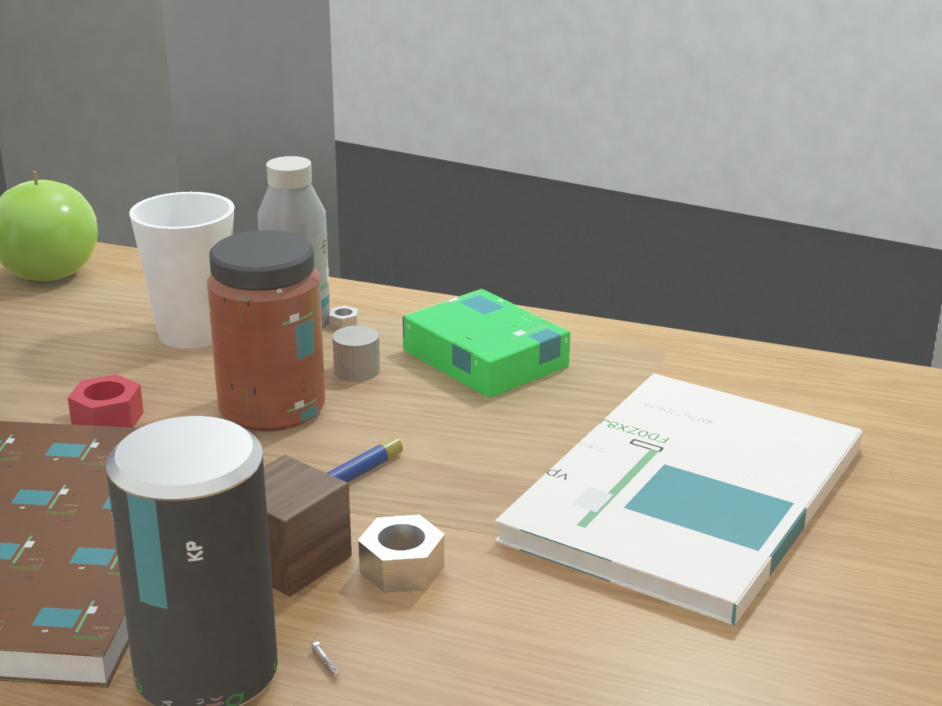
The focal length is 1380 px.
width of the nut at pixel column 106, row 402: 4.4 centimeters.
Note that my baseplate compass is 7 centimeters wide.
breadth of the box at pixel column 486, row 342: 10.1 centimeters.
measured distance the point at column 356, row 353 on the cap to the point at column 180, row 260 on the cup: 13.3 centimeters.
